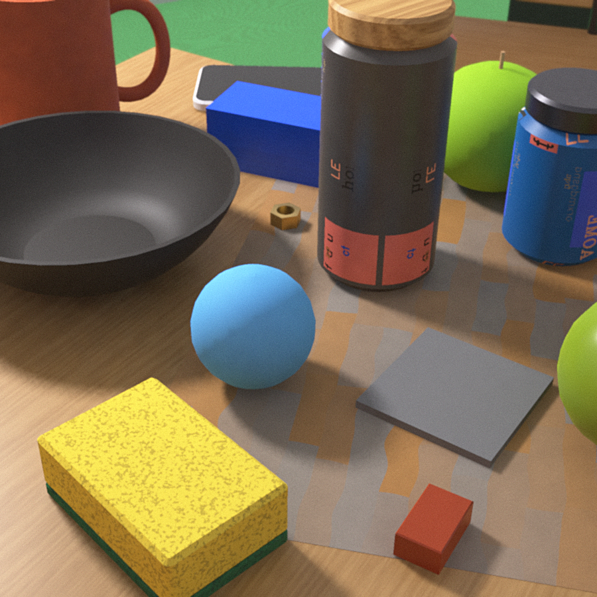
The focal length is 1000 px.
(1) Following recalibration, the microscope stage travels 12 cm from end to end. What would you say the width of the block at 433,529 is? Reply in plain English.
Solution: Width-wise, the block at 433,529 comes in at 2.2 cm.
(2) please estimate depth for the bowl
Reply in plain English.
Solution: Seen from the camera, the bowl lies at a depth of 58.5 cm.
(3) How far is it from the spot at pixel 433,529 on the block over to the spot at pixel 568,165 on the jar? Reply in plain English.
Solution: The distance from the spot at pixel 433,529 on the block to the spot at pixel 568,165 on the jar is 22.2 cm.
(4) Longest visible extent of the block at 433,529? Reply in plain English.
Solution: The true length of the block at 433,529, not its pixel size, is 3.2 cm.
